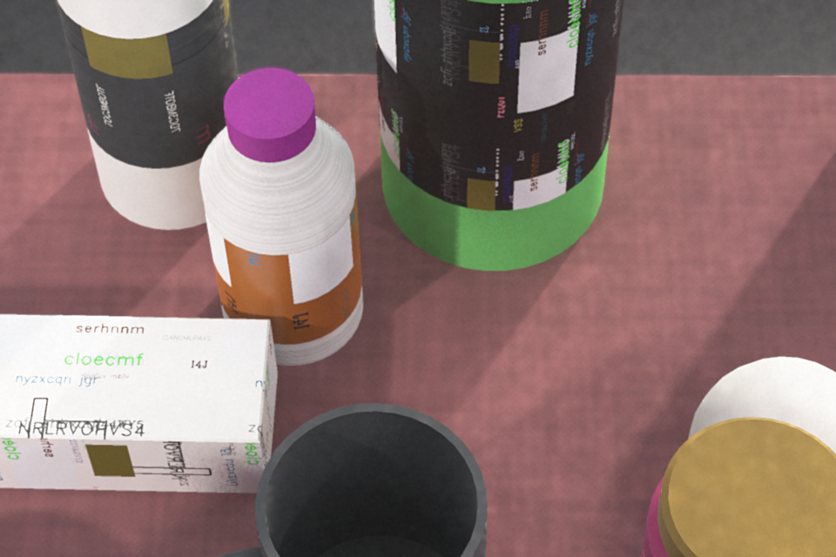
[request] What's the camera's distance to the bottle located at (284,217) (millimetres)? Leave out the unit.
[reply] 686
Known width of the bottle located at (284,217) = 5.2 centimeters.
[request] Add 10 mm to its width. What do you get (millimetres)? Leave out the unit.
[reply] 62
